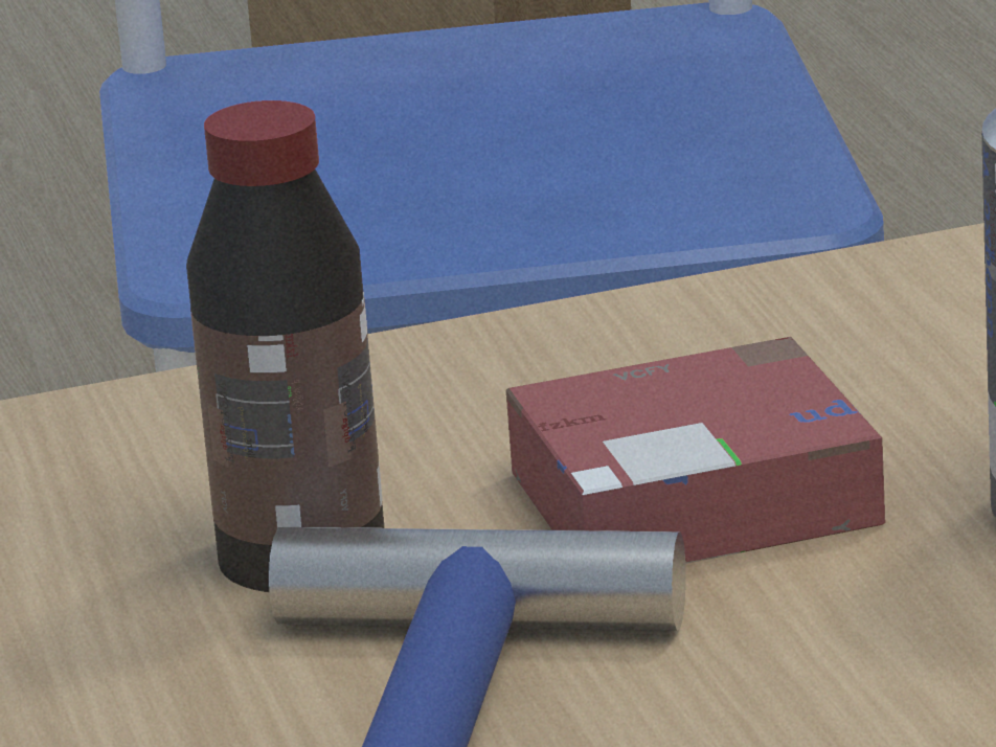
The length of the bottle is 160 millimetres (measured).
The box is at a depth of 1663 millimetres.
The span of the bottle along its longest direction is 160 millimetres.
